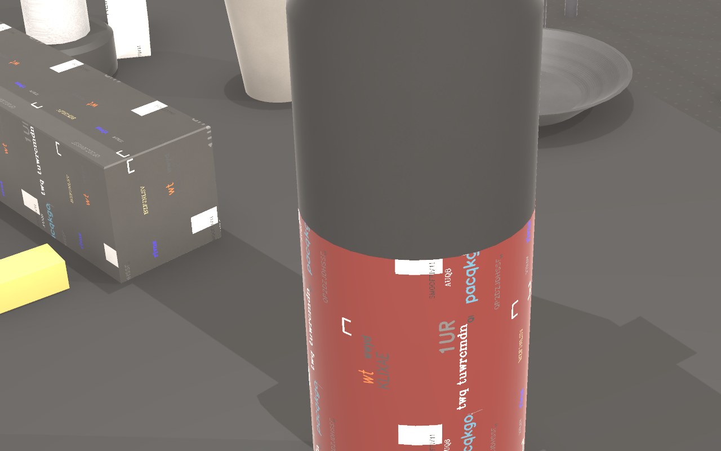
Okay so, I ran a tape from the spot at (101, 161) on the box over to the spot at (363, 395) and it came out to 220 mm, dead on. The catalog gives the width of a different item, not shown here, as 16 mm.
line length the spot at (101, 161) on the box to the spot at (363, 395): 220 mm
